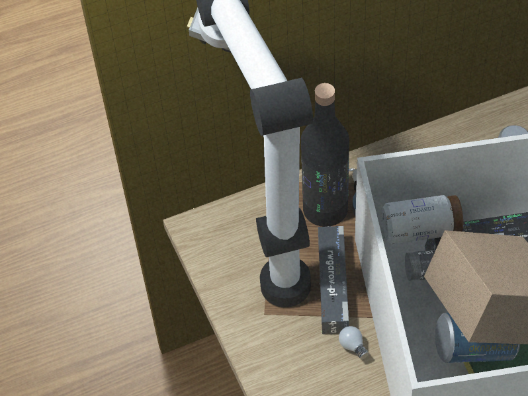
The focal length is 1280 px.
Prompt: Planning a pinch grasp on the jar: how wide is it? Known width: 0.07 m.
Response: 0.07 m.

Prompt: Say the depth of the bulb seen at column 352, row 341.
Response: 2.23 m.

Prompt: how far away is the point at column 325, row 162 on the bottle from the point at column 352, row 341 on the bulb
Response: 0.32 m.

